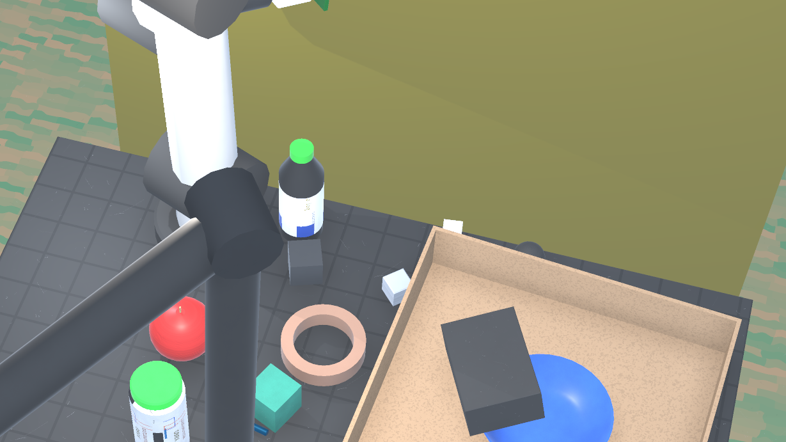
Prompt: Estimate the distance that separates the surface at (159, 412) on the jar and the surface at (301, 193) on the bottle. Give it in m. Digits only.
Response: 0.37

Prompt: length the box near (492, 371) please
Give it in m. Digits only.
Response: 0.15

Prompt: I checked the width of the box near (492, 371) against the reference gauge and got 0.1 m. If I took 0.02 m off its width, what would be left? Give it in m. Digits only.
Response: 0.08

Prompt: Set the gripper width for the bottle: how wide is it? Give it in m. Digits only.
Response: 0.06

